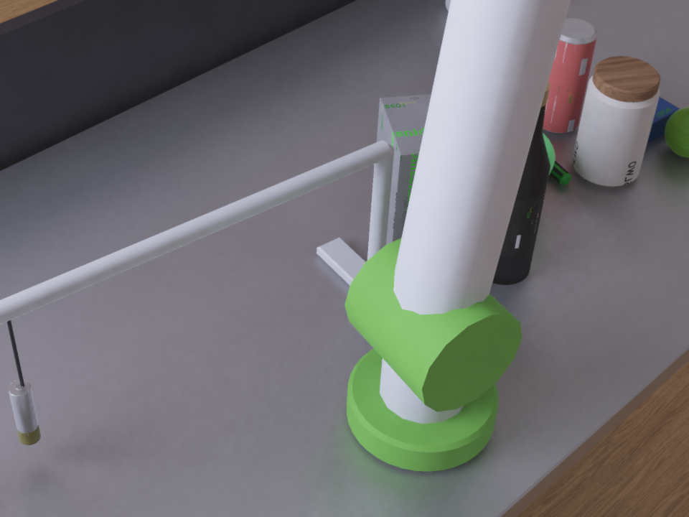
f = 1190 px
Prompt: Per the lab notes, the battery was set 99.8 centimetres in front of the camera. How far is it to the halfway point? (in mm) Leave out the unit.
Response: 499

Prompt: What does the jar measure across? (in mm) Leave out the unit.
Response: 76

